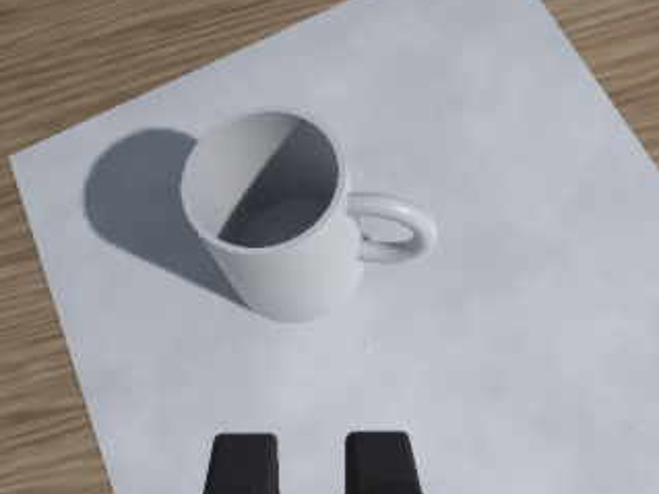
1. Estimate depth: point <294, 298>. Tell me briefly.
Roughly 35.5 cm.
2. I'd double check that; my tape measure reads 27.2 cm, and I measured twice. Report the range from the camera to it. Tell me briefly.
27.2 cm.
